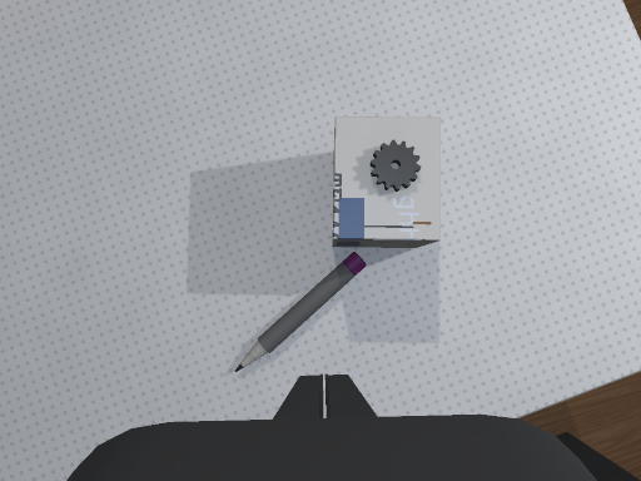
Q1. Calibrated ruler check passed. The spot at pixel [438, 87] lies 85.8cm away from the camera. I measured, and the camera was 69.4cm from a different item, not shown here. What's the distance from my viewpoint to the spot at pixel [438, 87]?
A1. 85.8cm

